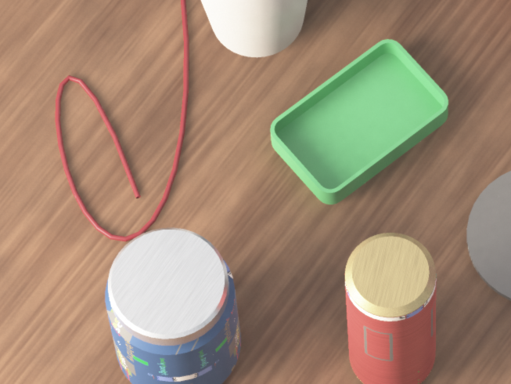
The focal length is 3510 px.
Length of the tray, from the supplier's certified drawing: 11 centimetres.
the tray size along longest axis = 11 centimetres
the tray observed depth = 226 centimetres
